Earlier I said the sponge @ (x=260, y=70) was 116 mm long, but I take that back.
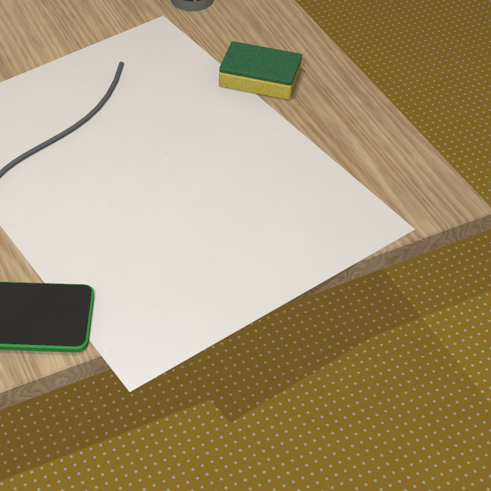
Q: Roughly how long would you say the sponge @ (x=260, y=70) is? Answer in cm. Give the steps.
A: Distance ≈ 111.1 cm
Endpoints: (221, 62), (298, 77)
Apparent size = √((298 − 221)² + (77 − 62)²) = 78 px
Focal length ≈ 970 px
Real size = distance × apparent size / focal length = 111.1 × 78 / 970 = 8.9 cm
